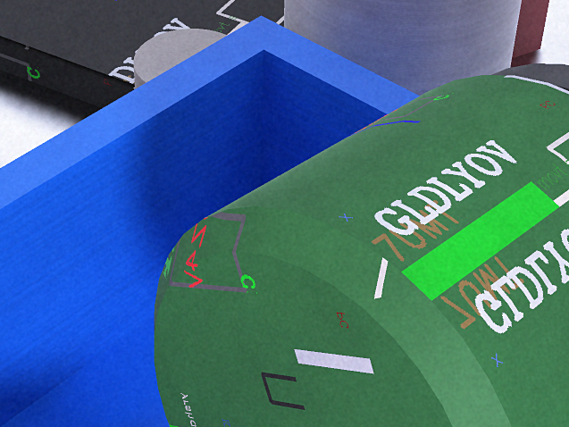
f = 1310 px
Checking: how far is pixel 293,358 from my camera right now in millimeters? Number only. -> 229
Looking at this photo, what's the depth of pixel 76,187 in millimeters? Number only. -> 335
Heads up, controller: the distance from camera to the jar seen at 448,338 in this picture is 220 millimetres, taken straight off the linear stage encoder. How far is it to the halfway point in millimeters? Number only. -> 110
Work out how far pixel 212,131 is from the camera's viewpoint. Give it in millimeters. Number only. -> 391
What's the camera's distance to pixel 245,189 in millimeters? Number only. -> 420
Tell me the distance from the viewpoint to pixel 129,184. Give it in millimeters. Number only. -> 371
